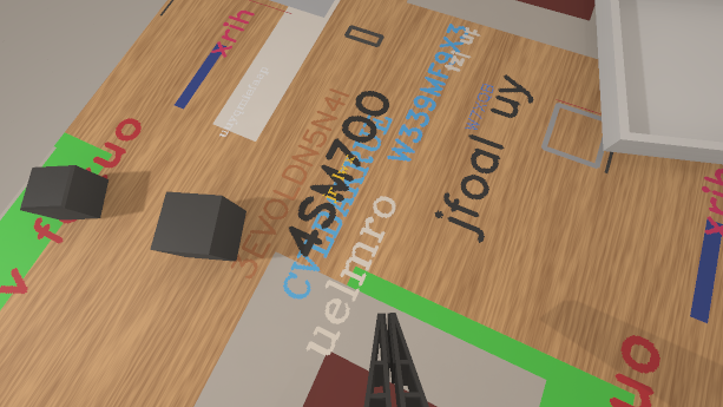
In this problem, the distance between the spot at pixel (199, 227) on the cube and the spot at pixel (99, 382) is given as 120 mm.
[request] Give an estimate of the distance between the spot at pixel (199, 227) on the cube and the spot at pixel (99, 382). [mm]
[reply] 120
